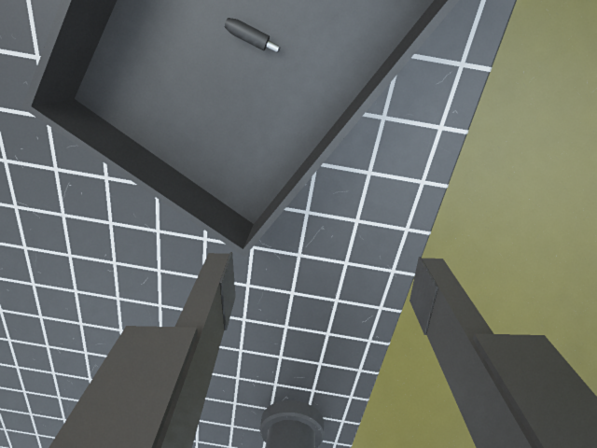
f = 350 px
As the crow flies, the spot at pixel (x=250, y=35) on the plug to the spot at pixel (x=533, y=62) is 110.8 centimetres.
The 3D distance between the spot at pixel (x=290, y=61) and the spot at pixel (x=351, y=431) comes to 49 centimetres.
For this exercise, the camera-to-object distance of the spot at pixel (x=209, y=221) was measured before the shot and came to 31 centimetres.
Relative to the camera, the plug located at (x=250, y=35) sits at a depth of 27.2 centimetres.
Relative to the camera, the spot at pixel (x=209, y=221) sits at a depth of 31 centimetres.
